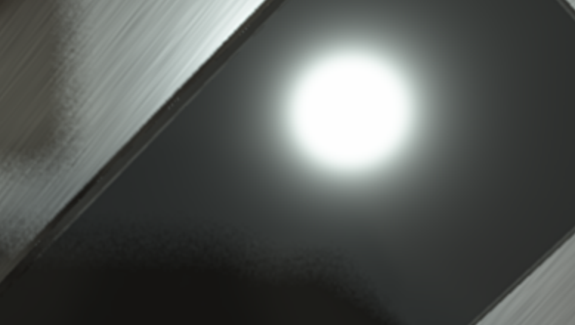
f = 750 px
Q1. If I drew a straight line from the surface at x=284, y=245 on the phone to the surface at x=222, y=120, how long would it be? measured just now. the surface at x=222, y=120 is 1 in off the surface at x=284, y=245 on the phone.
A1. 1 in

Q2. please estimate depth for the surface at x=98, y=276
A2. 5 in

